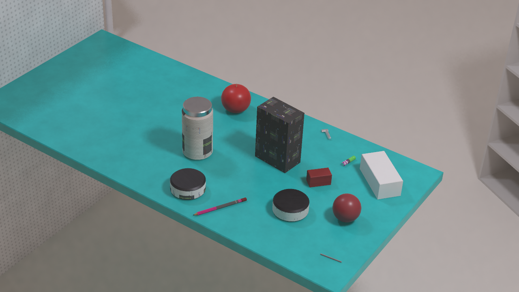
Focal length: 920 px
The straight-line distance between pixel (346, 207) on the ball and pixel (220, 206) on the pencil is 0.3 metres.
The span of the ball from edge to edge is 0.07 metres.
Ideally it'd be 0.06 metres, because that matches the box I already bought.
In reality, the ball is 0.07 metres wide.
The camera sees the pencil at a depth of 2.15 metres.
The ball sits 2.09 metres from the camera.
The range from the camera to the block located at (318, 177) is 2.22 metres.
